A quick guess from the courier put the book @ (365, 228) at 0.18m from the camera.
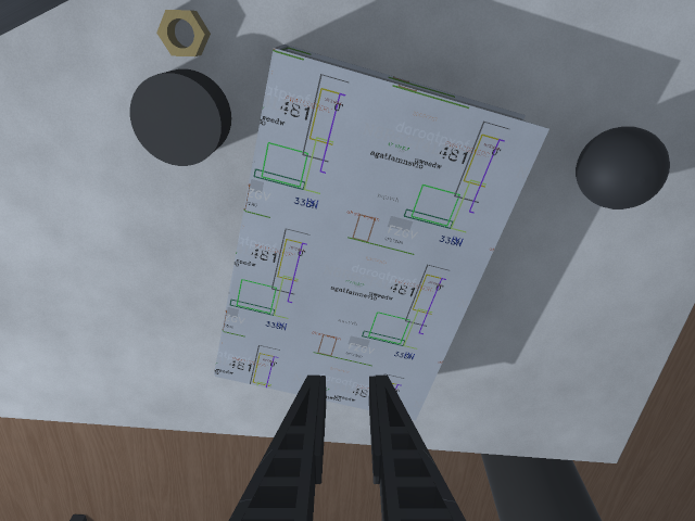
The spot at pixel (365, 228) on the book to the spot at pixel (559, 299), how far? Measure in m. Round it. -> around 0.14m
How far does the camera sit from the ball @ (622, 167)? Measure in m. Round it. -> around 0.21m
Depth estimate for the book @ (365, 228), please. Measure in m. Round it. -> around 0.23m
